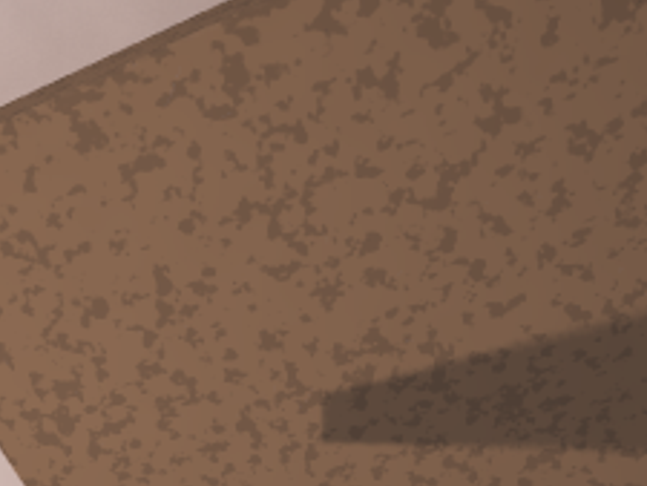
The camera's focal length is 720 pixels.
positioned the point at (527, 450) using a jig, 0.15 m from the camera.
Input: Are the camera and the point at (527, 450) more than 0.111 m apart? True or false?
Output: true
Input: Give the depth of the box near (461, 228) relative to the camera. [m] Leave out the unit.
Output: 0.13
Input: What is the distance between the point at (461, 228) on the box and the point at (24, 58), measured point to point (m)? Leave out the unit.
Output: 0.091
